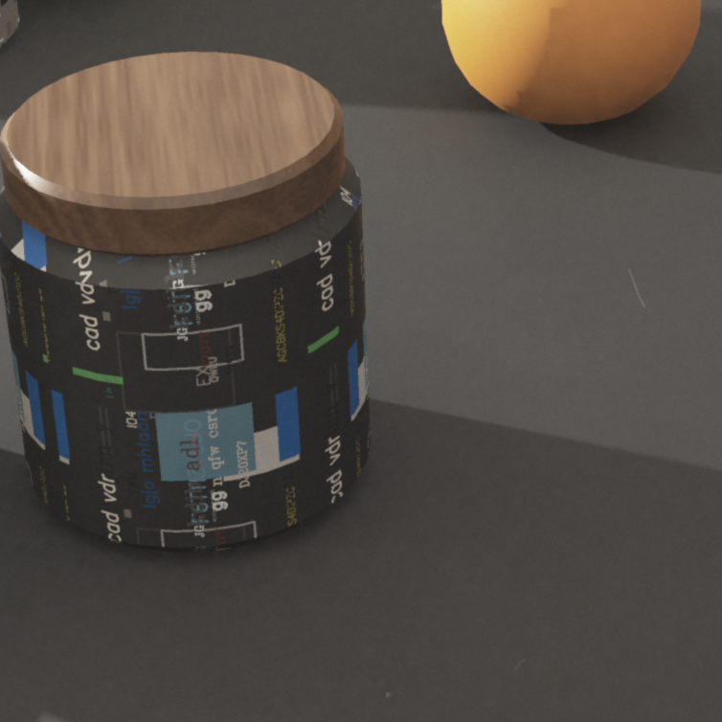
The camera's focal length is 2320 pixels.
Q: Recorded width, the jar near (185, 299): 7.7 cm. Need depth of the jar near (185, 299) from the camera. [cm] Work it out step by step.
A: Actual size = 7.7 cm, as given
Endpoints: (5, 314), (364, 290)
Size in pixels = √((364 - 5)² + (314 - 290)²) = 360 px
Depth = focal length · actual size / size in pixels = 2320 · 7.7 / 360 = 49.6 cm
